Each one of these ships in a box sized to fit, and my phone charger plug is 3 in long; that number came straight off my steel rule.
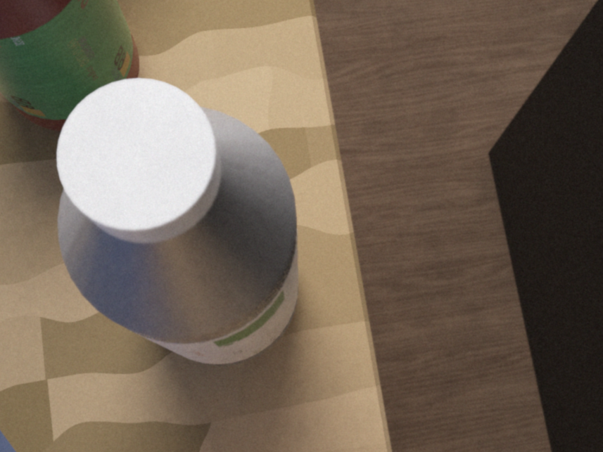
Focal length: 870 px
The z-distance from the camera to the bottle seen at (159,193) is 6.5 in.
